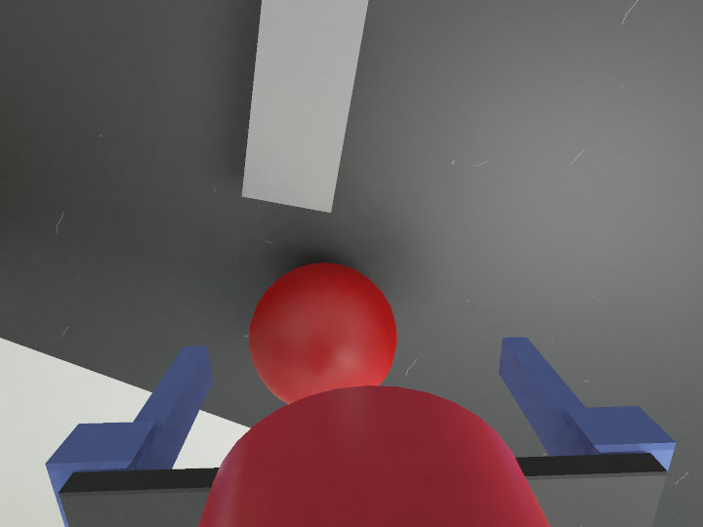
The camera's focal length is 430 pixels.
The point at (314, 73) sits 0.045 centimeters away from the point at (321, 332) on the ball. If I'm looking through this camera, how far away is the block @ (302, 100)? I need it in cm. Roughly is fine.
14 centimeters
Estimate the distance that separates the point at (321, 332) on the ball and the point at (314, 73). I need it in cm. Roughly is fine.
It looks closer to 8 centimeters, so I'd double-check that 0.045 centimeters.
